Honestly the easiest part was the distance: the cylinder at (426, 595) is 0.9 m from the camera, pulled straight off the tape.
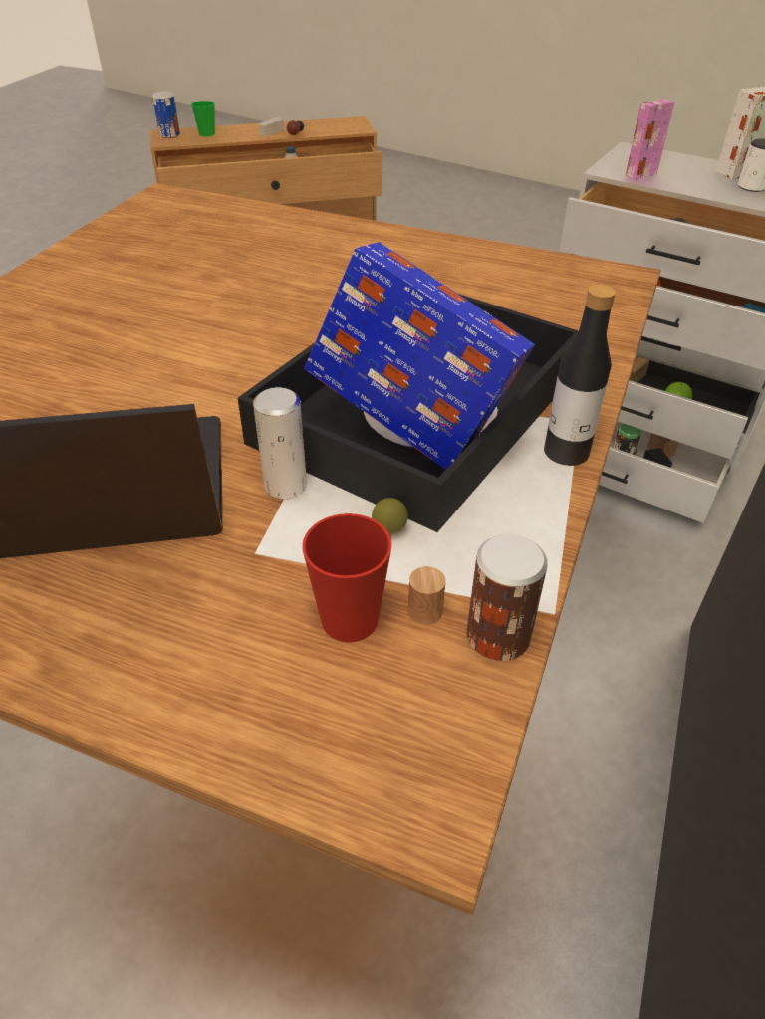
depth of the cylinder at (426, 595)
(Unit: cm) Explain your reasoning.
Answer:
Distance = 90.0 cm (as stated)
So the depth is 90.0 cm.
